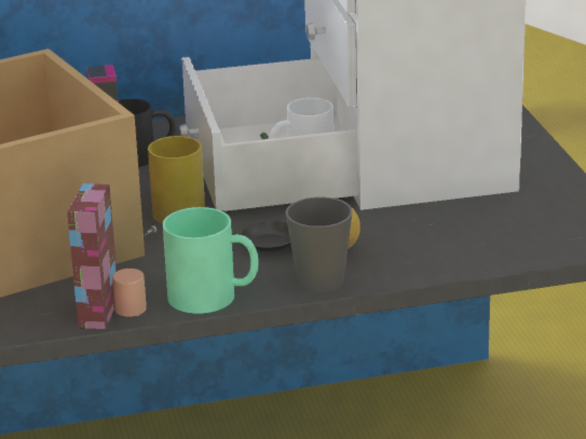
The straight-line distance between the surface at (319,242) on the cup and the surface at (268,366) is 0.95 metres.
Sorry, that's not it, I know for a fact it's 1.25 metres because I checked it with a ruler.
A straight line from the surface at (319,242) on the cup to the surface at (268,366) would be 1.25 metres long.
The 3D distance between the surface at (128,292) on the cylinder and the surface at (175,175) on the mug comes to 0.36 metres.
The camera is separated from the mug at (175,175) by 3.36 metres.
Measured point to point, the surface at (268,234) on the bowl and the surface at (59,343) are 0.51 metres apart.
